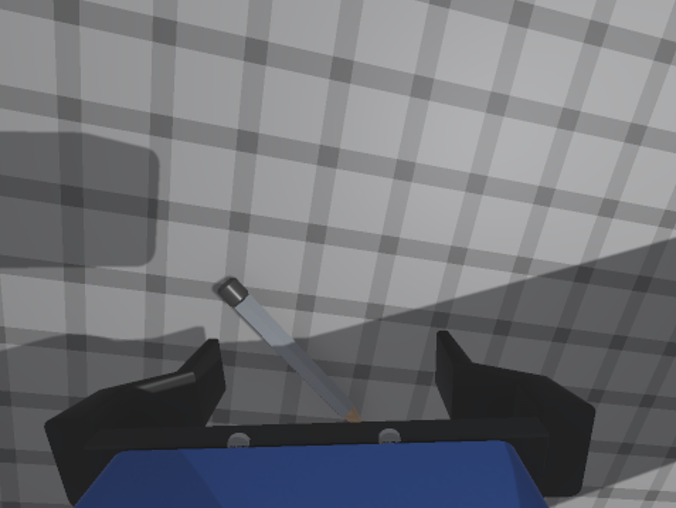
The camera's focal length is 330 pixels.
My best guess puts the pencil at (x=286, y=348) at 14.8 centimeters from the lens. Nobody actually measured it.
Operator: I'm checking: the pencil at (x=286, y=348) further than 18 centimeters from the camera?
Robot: no
